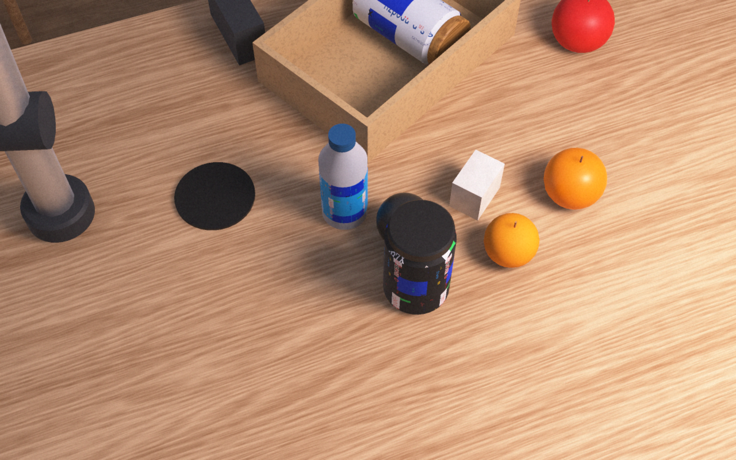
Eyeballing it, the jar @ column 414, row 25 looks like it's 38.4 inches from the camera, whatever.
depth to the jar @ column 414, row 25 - 49.1 inches.
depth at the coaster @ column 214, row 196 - 46.8 inches.
